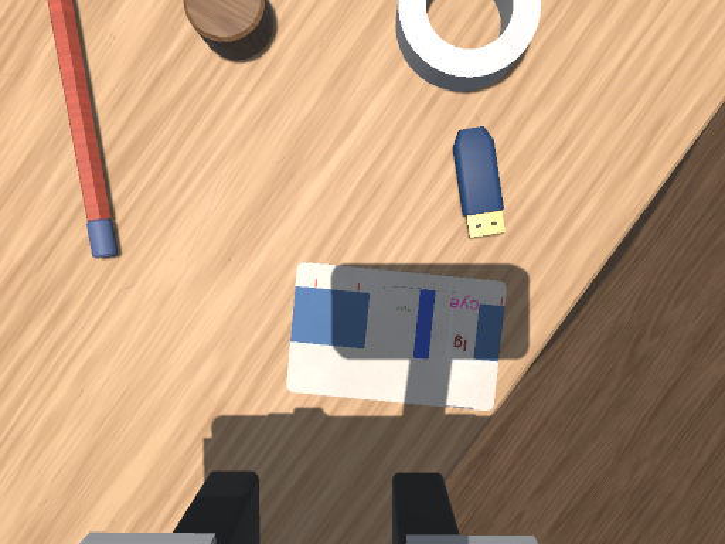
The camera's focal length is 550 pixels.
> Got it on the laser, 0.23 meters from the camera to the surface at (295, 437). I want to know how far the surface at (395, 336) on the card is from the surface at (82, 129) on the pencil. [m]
around 0.147 meters
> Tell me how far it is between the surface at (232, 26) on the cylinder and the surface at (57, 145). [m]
around 0.089 meters
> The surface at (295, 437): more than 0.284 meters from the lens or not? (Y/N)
N
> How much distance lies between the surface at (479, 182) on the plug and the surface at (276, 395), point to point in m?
around 0.119 meters
